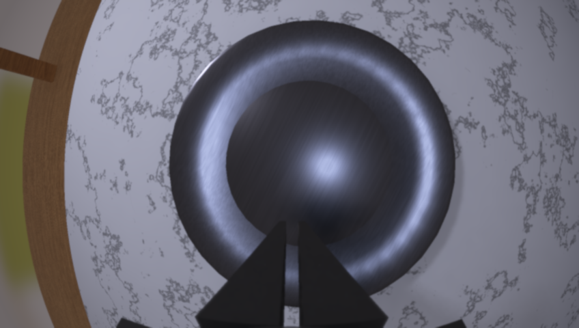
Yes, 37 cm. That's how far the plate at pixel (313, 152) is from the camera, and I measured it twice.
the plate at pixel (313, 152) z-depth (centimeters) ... 37
